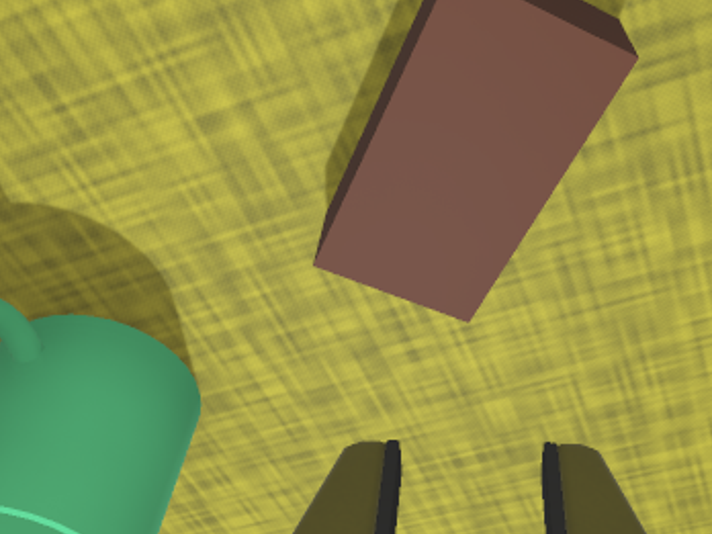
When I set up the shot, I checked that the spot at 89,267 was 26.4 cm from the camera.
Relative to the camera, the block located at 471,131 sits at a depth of 19 cm.
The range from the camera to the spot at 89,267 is 26.4 cm.
